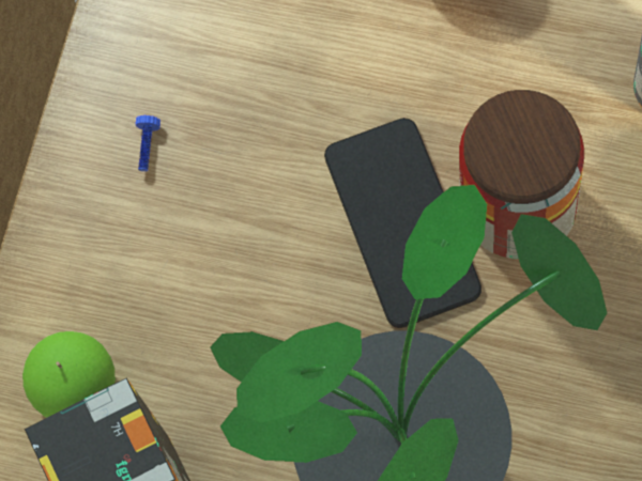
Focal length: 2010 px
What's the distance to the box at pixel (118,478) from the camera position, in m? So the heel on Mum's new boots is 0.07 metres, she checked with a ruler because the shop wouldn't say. 1.29 metres.
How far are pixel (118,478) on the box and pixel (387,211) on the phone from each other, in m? 0.34 metres.
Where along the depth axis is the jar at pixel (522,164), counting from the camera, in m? 1.39 metres.
